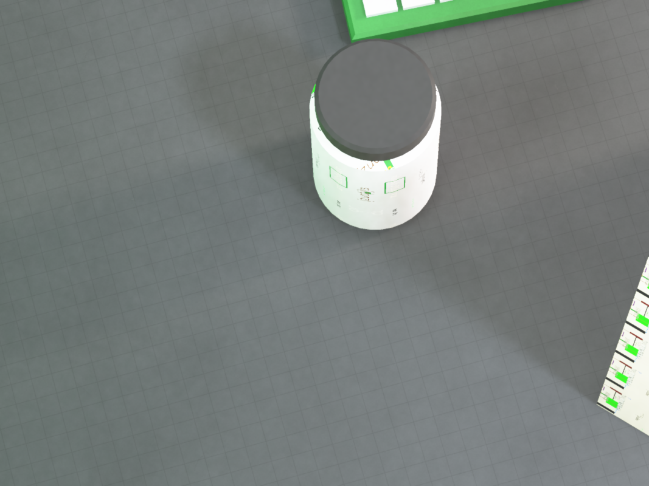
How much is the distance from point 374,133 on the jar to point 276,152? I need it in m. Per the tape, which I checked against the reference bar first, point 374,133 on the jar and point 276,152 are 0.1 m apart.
The vector from point 374,133 on the jar to point 276,152 has a length of 0.1 m.

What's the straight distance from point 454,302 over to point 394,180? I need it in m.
Taking depth into account, point 454,302 and point 394,180 are 0.07 m apart.

